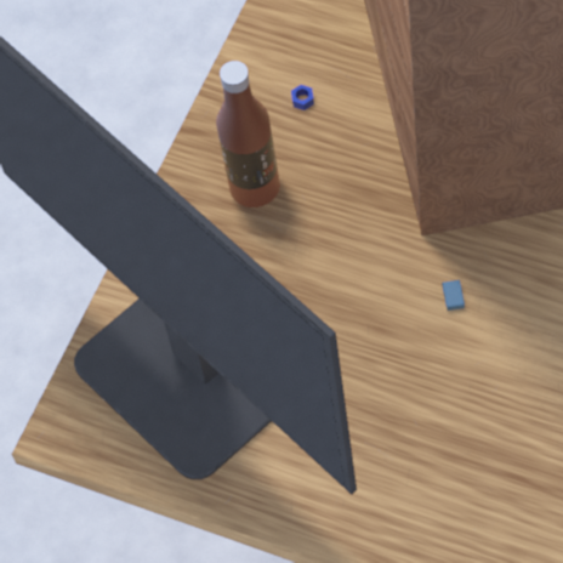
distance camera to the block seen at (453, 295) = 2.32 metres
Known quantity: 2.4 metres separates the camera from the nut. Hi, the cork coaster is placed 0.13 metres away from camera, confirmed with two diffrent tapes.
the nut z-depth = 2.4 metres
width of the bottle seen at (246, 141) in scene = 0.06 metres
